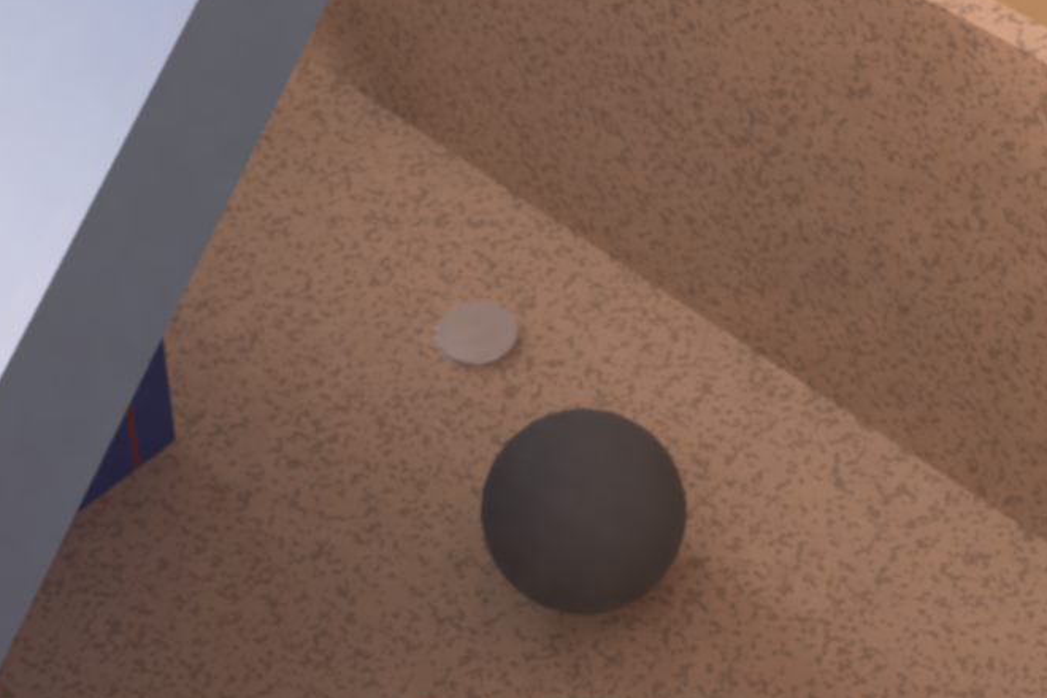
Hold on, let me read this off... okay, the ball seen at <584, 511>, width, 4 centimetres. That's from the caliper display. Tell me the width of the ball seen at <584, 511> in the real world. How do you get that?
True size = 4.0 cm (as stated)
Answer: 4.0 cm
